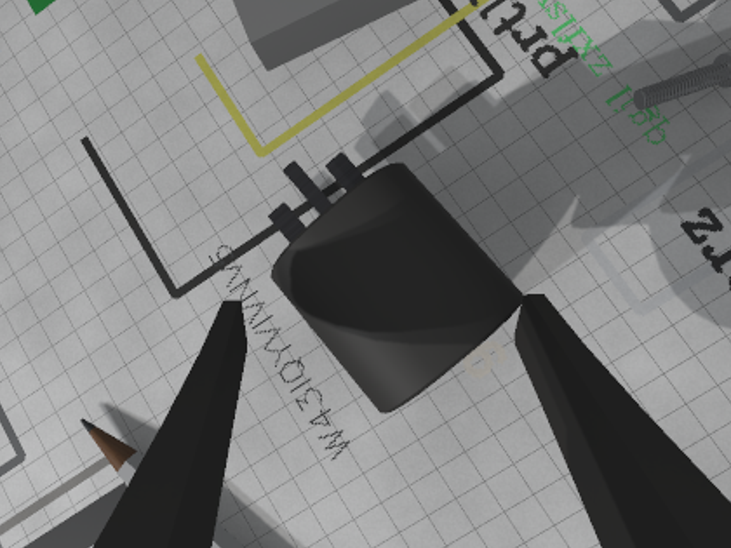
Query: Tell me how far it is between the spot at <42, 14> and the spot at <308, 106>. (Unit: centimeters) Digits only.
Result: 10.4
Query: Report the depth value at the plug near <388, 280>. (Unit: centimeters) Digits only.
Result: 10.7
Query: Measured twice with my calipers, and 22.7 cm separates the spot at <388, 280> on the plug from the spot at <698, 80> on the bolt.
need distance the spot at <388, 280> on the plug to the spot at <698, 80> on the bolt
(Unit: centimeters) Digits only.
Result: 22.7
